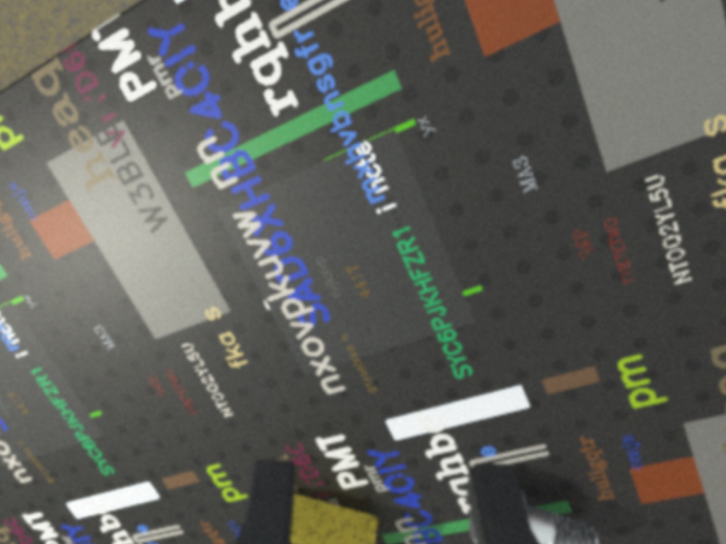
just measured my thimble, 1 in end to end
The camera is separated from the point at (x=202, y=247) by 9.7 in.
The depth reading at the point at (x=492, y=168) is 8.5 in.
